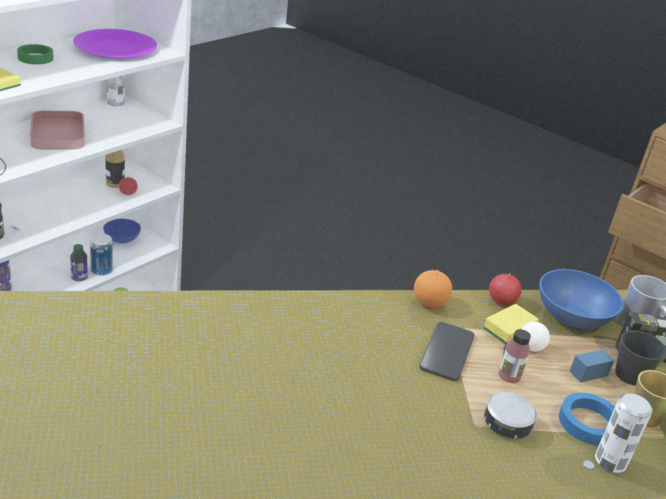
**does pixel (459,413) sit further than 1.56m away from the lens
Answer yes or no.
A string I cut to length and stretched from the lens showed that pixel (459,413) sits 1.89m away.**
Yes

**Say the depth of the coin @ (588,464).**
1.8m

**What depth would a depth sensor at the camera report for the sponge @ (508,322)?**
2.15m

